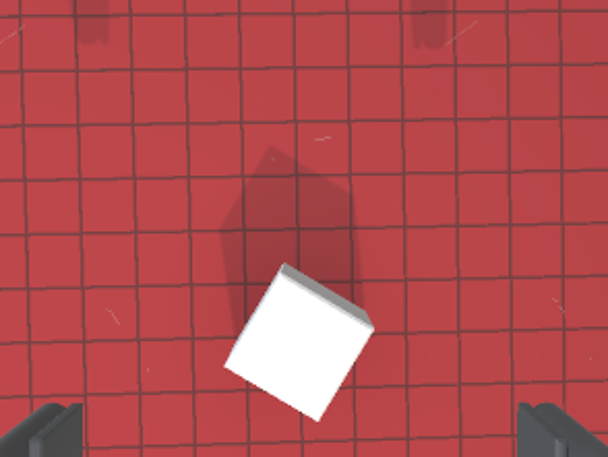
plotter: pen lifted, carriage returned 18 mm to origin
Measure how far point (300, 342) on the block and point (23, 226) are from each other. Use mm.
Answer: Approx. 105 mm
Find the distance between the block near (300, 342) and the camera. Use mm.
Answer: Approx. 196 mm
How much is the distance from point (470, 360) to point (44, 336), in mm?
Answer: Approx. 146 mm
